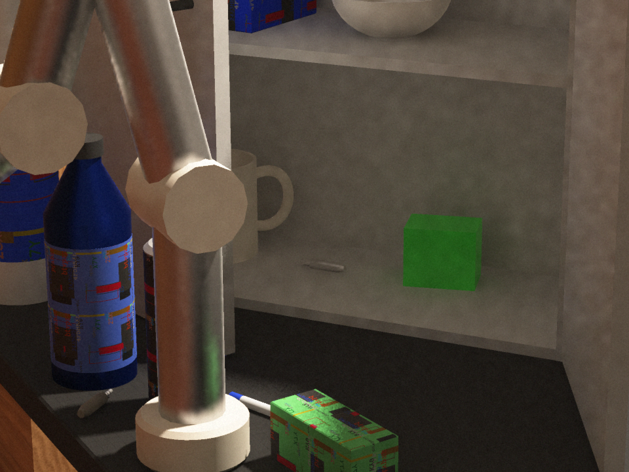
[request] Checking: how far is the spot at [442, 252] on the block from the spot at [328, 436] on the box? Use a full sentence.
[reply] The direct distance between the spot at [442, 252] on the block and the spot at [328, 436] on the box works out to 39.1 cm.
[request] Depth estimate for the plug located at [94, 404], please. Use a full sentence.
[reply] The scene depth at the plug located at [94, 404] is 133.6 cm.
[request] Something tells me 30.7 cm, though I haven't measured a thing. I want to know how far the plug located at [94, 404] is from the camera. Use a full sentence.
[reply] Along the camera's viewing axis, the plug located at [94, 404] is 133.6 cm out.
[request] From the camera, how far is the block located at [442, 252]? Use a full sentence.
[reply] Relative to the camera, the block located at [442, 252] sits at a depth of 155.3 cm.
